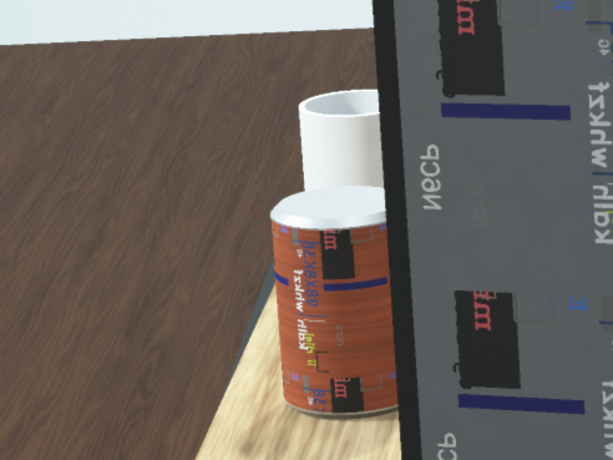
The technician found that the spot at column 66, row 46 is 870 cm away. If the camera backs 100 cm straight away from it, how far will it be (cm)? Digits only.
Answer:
970
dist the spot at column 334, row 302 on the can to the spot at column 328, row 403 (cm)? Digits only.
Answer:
8
